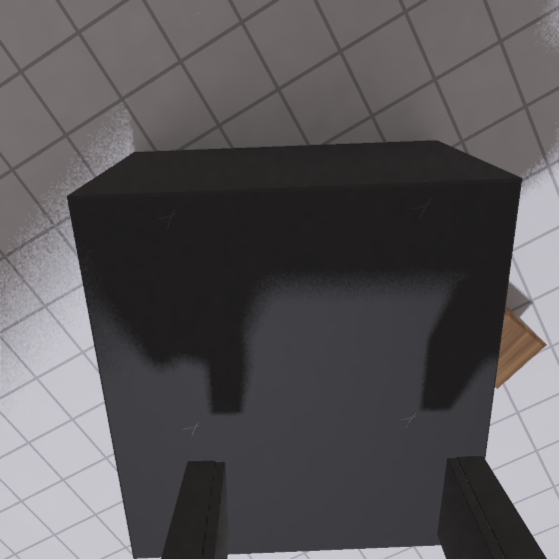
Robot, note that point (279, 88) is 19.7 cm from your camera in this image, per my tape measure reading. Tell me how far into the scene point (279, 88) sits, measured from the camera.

19.7 cm

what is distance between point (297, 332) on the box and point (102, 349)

5.5 cm

